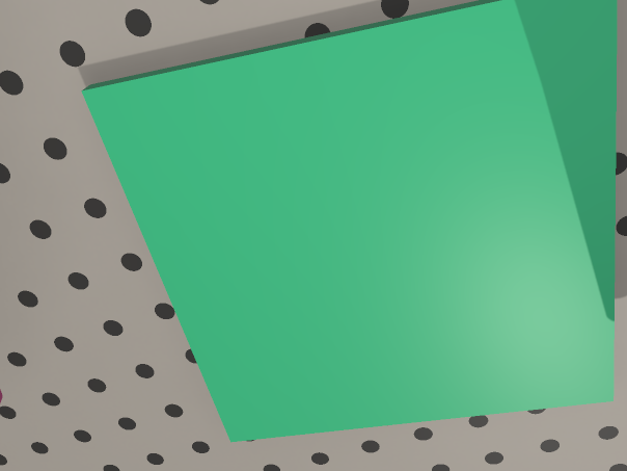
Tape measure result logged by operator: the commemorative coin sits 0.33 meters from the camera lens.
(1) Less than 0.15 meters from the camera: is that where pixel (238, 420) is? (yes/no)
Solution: Yes.
